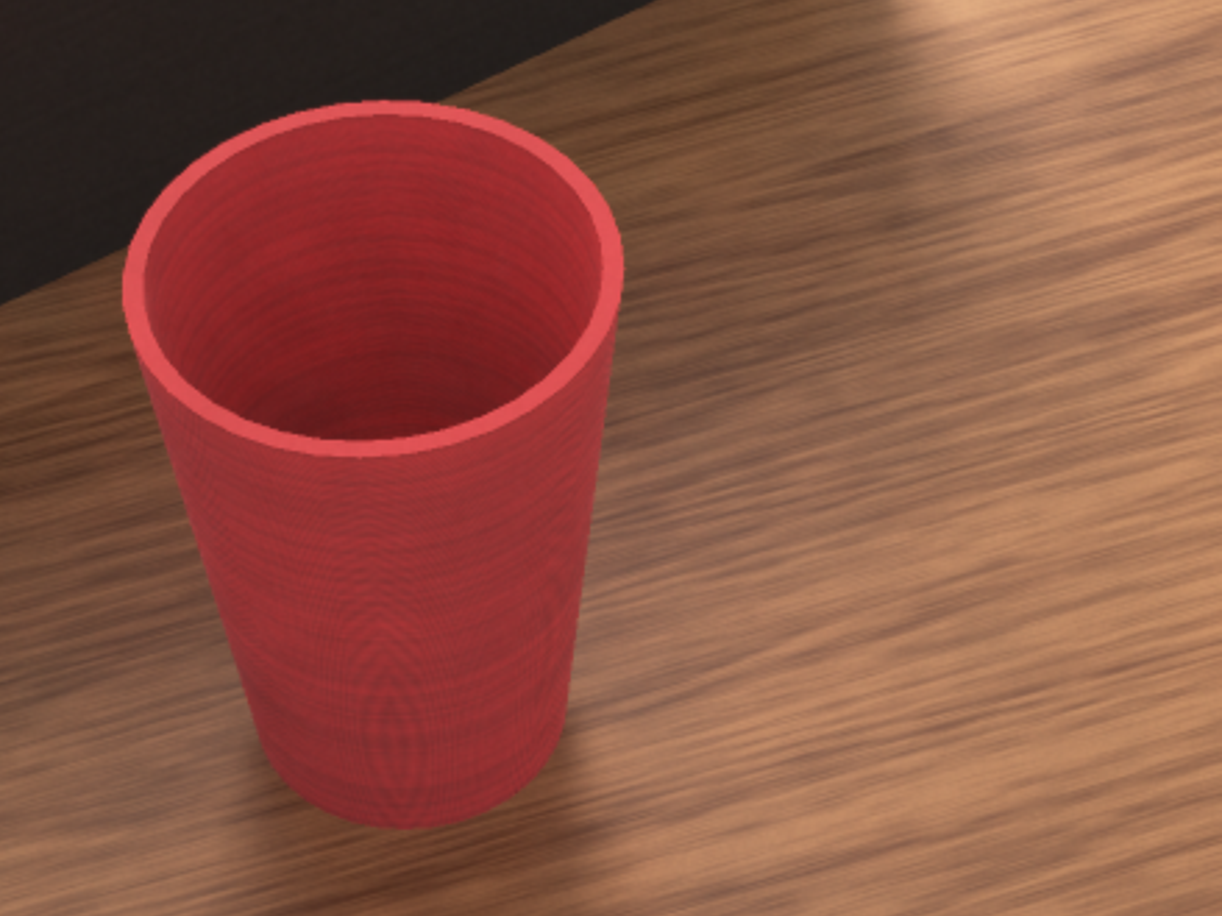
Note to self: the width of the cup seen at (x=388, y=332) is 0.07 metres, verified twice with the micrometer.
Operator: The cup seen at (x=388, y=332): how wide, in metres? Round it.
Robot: 0.07
